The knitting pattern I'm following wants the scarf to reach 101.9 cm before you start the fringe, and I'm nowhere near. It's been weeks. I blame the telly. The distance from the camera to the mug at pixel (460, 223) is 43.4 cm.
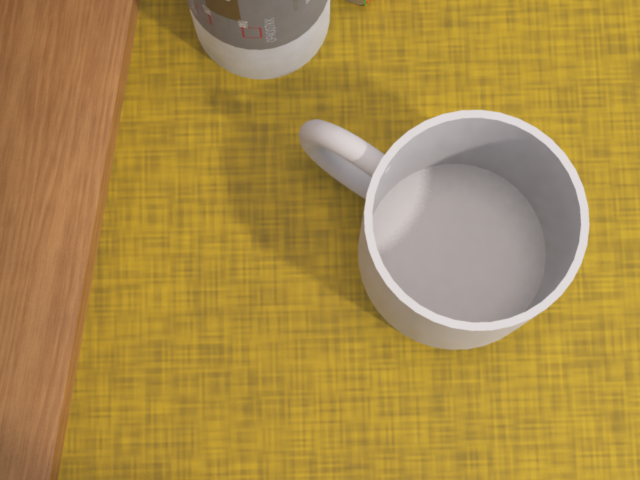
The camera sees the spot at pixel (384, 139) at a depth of 44.3 cm.
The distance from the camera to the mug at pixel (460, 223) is 43.4 cm.
